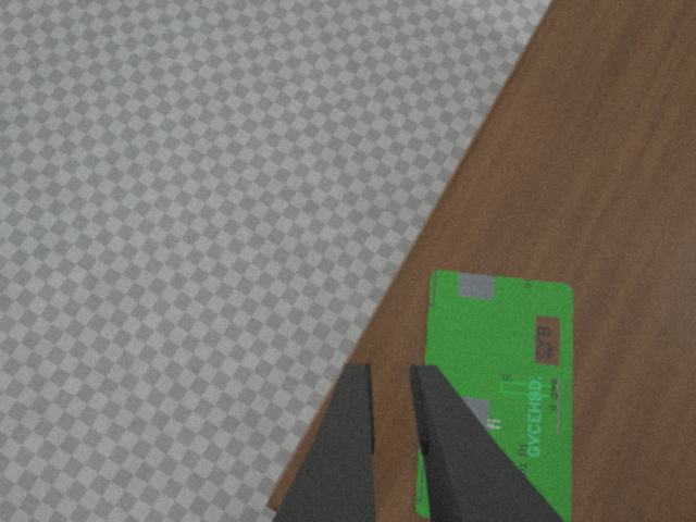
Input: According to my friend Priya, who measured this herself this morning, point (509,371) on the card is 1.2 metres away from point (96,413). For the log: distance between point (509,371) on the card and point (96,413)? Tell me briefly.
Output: Using the given value, 1.2 metres.
